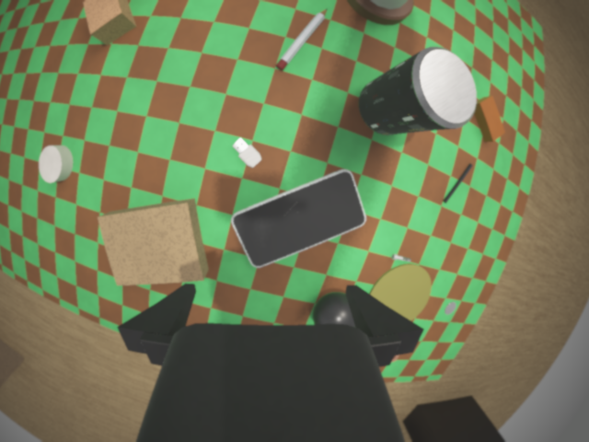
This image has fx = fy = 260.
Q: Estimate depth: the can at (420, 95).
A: 15.4 centimetres
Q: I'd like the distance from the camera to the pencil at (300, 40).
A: 23.2 centimetres
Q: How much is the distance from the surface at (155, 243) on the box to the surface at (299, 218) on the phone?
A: 15.9 centimetres
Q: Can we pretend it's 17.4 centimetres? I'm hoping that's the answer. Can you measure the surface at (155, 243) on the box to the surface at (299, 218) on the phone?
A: 15.9 centimetres
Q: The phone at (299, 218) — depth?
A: 28.2 centimetres
